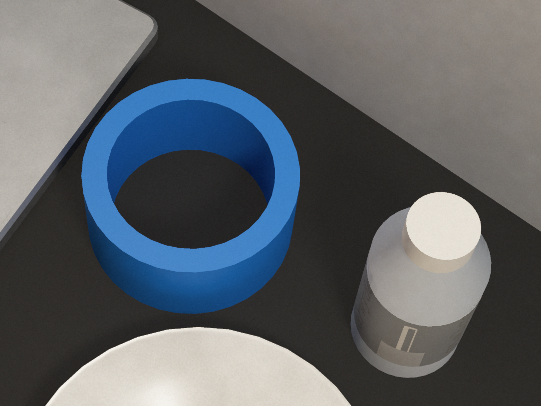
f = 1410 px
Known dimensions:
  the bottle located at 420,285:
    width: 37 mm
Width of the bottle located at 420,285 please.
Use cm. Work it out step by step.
Actual span: about 3.7 cm (your figure)
No estimate is needed, so the answer is 3.7 cm.
